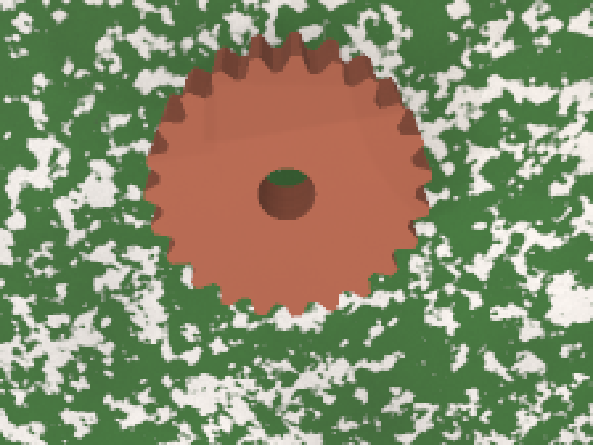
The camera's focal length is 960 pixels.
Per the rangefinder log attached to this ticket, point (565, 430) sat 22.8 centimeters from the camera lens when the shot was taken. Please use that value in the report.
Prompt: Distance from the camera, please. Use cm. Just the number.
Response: 22.8

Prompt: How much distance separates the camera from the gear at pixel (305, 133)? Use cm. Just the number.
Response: 17.8

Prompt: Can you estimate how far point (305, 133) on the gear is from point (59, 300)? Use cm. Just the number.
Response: 7.2

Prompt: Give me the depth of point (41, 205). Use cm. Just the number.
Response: 20.1

